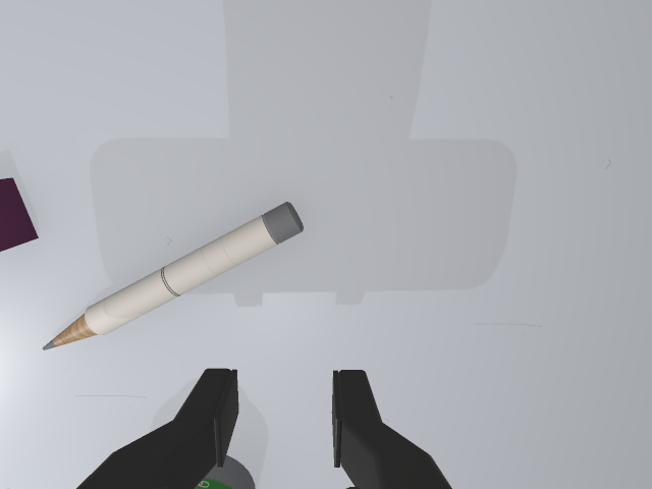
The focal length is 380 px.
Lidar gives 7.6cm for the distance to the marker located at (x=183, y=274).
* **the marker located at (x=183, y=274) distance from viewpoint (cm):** 7.6
